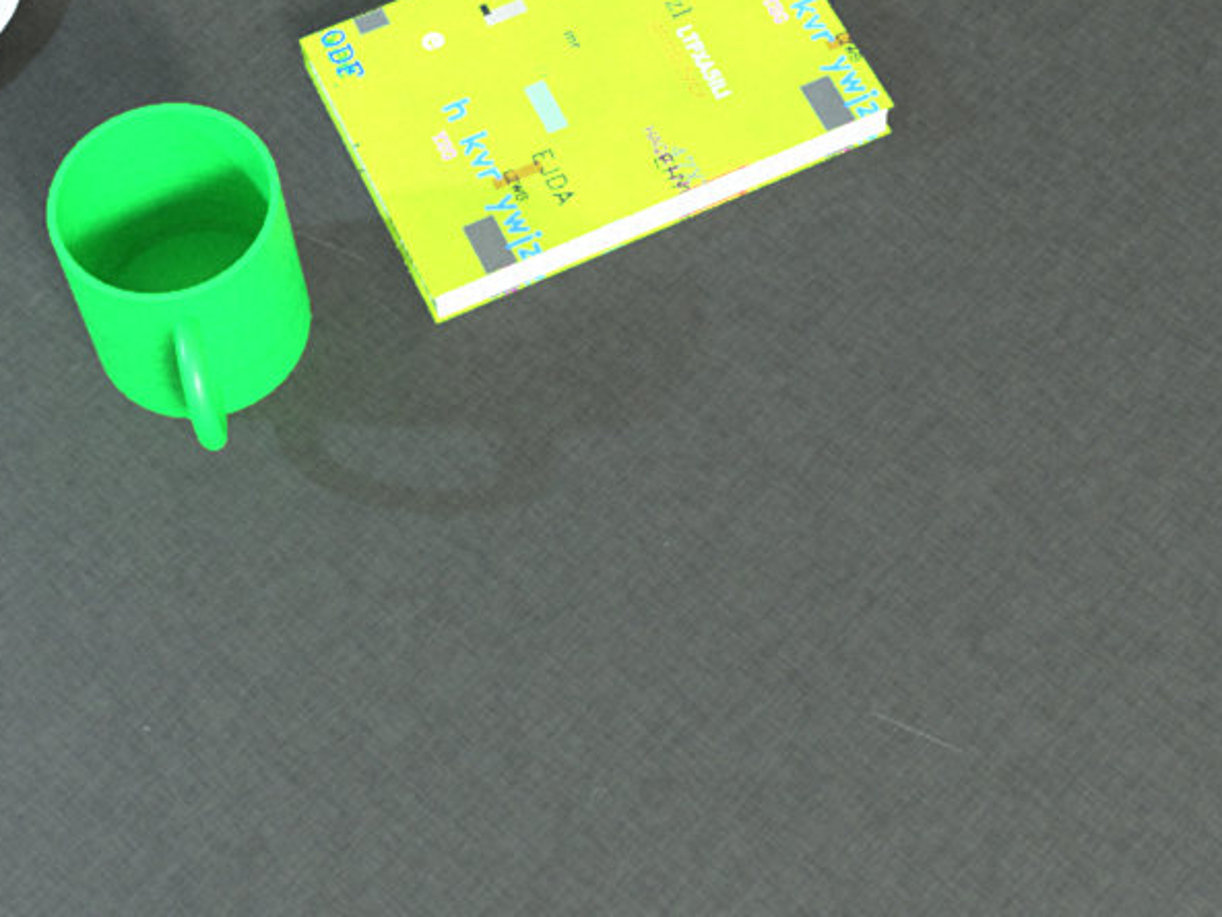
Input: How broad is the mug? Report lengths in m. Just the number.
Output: 0.085
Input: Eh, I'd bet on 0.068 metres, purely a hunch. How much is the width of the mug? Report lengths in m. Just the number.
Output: 0.085
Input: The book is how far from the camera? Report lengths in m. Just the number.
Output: 1.098
